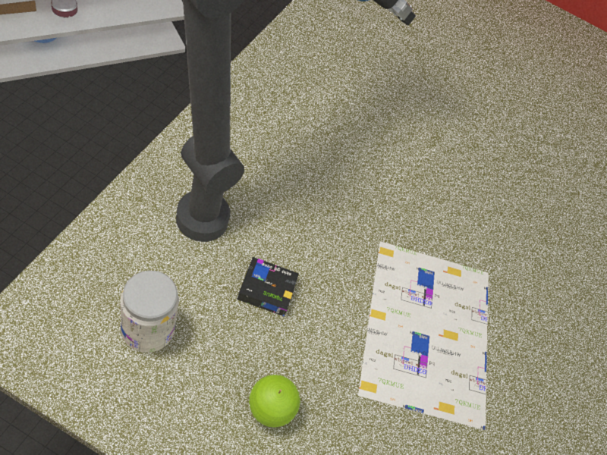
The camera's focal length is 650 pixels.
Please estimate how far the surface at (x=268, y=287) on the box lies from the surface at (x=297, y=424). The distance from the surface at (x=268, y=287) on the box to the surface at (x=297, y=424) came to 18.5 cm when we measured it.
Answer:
18.5 cm
